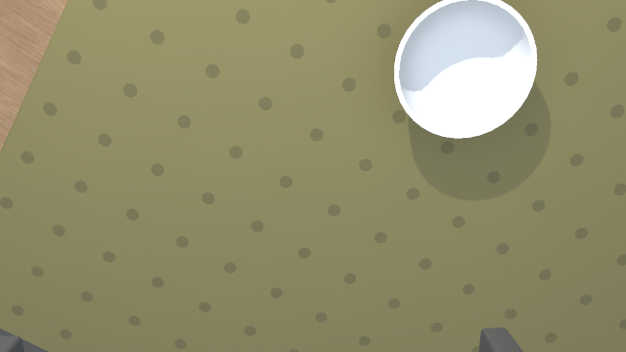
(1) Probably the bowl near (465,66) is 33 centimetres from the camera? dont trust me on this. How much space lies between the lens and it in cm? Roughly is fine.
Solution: About 31 centimetres
